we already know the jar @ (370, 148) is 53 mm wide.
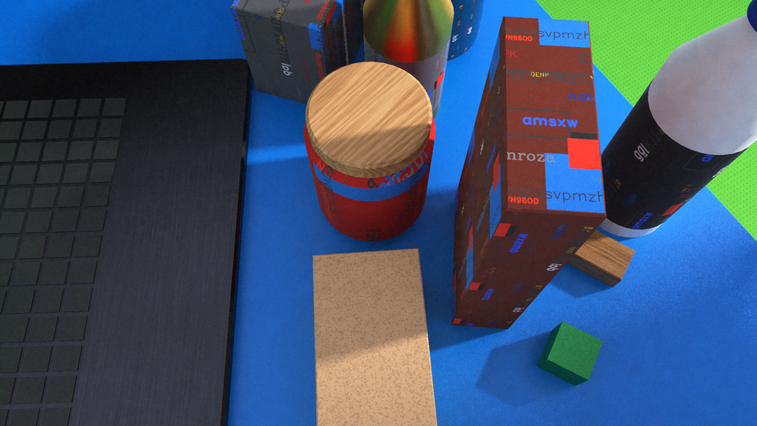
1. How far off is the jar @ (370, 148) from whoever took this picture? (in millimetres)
230
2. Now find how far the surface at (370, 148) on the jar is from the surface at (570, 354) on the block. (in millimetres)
127
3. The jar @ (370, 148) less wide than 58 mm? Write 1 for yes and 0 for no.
1
